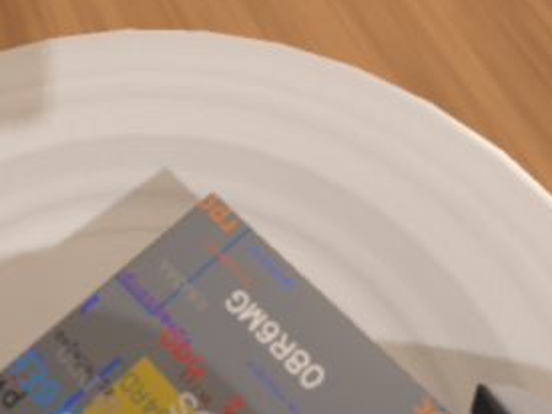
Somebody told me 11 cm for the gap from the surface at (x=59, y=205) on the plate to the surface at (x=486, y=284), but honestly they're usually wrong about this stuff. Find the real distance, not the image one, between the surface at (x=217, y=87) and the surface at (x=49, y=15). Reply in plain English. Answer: The segment joining the surface at (x=217, y=87) and the surface at (x=49, y=15) has a length of 6.4 cm.
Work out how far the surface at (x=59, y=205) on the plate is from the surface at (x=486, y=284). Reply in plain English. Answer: Measured point to point, the surface at (x=59, y=205) on the plate and the surface at (x=486, y=284) are 9.6 cm apart.
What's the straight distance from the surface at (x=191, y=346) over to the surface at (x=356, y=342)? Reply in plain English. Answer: Between the surface at (x=191, y=346) and the surface at (x=356, y=342), the distance is 2.8 cm.
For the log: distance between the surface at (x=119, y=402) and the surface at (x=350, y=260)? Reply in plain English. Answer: The vector from the surface at (x=119, y=402) to the surface at (x=350, y=260) has a length of 6.5 cm.
